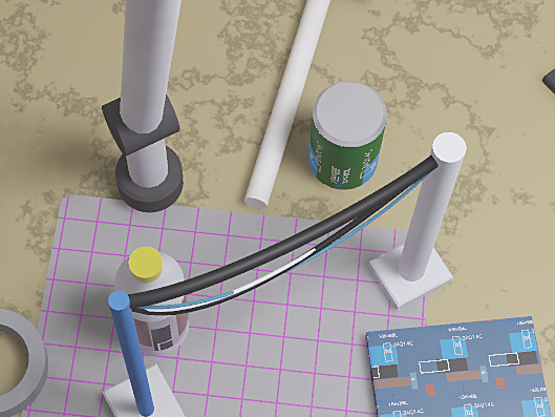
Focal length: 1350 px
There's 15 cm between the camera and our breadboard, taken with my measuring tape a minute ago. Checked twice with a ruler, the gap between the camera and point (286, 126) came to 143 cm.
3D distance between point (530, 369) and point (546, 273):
11 cm
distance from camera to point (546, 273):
139 cm
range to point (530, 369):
133 cm
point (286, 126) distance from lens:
143 cm
